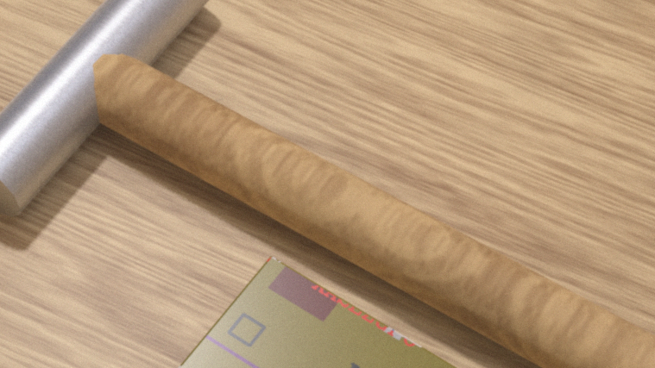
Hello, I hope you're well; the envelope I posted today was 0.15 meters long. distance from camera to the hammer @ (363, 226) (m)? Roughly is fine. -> About 0.52 meters.
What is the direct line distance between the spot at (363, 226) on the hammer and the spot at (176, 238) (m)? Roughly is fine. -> About 0.07 meters.
